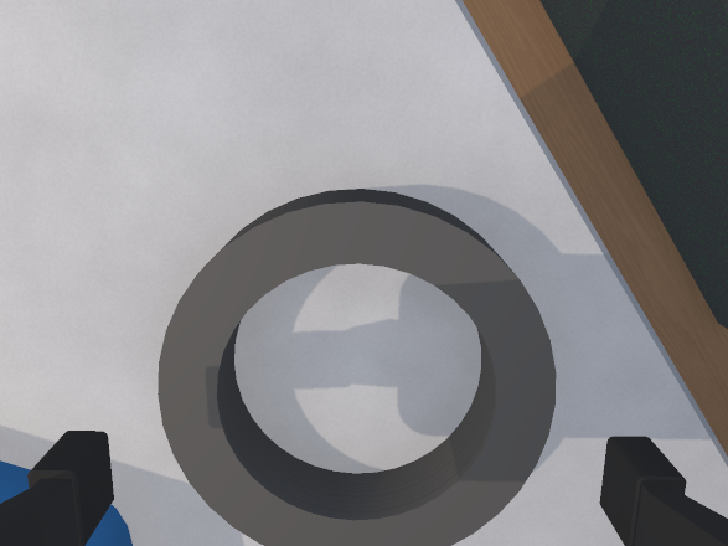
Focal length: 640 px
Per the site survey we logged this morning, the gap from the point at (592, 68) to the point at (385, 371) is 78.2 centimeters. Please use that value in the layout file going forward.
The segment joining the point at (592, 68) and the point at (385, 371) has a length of 78.2 centimeters.
